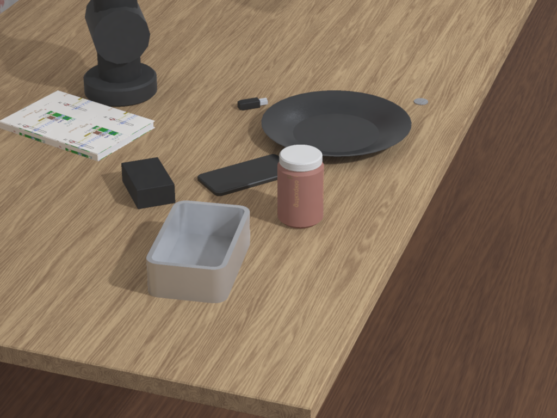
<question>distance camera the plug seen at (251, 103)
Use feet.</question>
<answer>9 ft.</answer>
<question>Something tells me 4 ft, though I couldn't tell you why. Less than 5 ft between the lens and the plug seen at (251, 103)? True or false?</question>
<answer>False.</answer>
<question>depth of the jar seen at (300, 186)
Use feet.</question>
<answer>7 ft.</answer>
